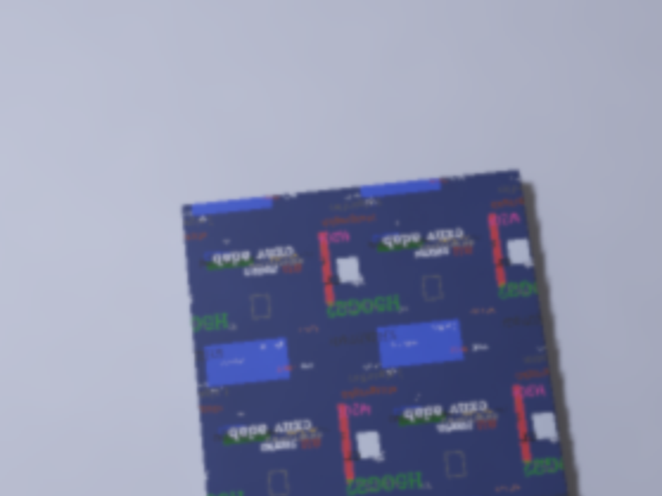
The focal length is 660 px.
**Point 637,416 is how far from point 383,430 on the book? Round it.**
10 centimetres

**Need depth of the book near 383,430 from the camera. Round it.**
25 centimetres

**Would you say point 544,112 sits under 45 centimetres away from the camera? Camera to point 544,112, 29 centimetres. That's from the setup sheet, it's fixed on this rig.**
yep

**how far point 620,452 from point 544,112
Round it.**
14 centimetres

